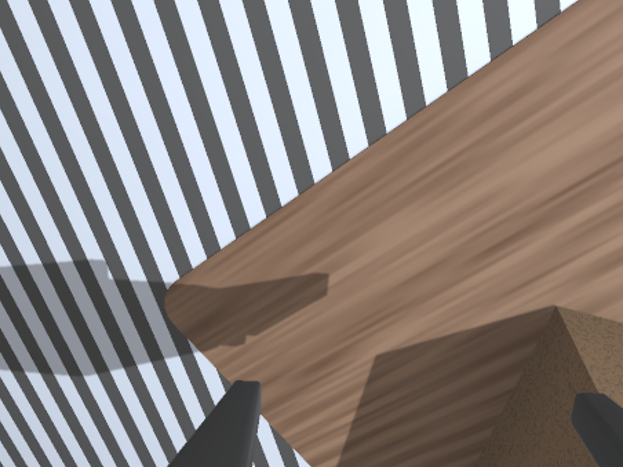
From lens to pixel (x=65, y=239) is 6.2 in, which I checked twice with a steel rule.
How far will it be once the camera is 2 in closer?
4.2 in
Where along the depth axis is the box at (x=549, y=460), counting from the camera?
approximately 5.1 in
